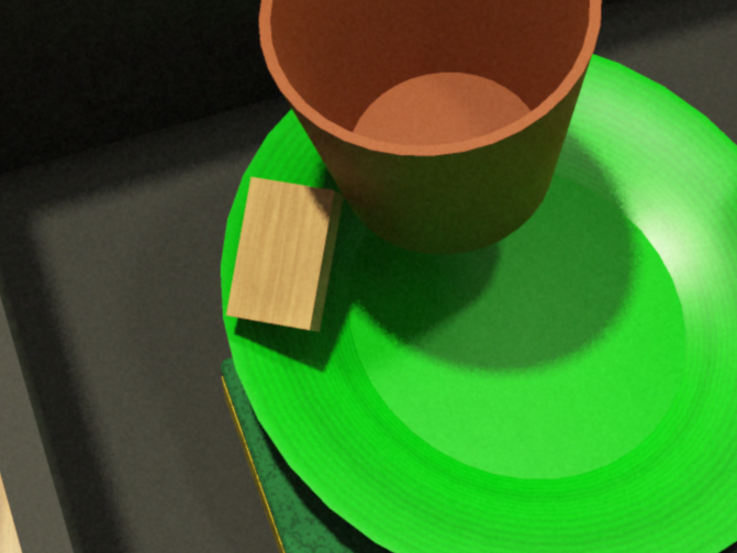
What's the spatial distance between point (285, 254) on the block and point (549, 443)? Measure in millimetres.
100 millimeters.
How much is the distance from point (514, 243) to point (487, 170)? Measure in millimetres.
107 millimeters.
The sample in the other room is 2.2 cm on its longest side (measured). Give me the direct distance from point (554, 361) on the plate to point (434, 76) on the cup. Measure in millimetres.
94 millimeters.
